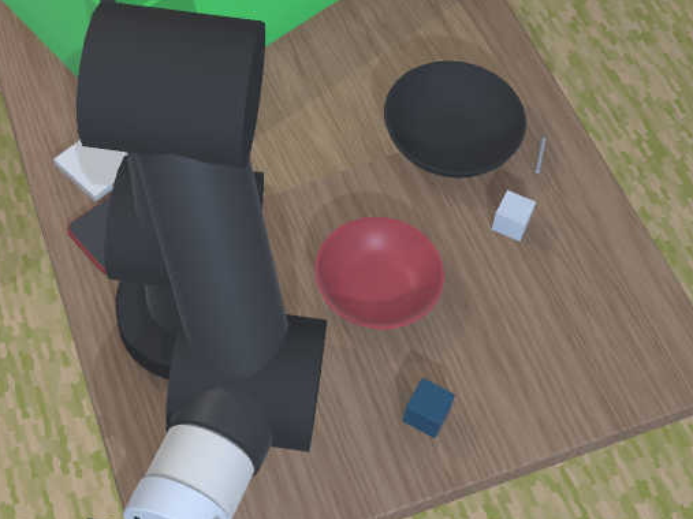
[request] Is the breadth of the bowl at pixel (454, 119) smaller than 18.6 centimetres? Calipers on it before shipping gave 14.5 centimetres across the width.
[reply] Yes.
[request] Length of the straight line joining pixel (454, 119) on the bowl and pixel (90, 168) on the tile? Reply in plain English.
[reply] Straight line: 38.2 centimetres.
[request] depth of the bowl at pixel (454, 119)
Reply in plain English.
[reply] It's 138.1 centimetres away.
